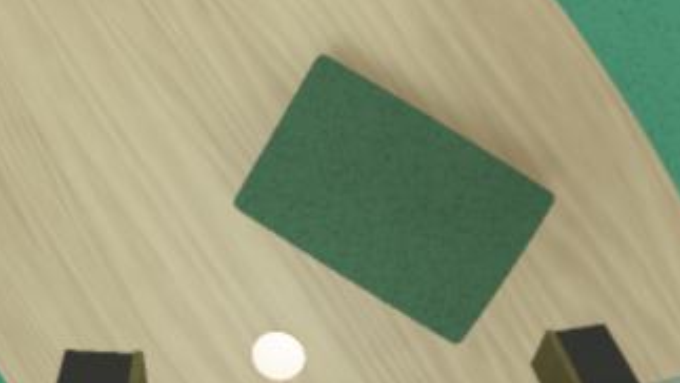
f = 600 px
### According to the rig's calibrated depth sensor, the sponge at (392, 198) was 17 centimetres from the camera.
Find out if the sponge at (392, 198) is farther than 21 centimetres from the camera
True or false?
false

